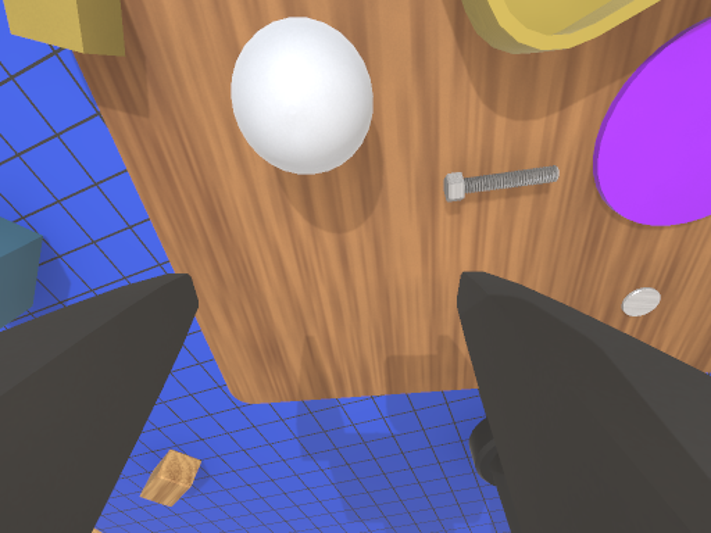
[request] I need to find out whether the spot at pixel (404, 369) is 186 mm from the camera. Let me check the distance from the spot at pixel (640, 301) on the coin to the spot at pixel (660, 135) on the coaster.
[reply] 101 mm.
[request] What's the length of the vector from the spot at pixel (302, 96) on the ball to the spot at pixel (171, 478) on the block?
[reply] 316 mm.
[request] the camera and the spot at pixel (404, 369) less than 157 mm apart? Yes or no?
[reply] No.
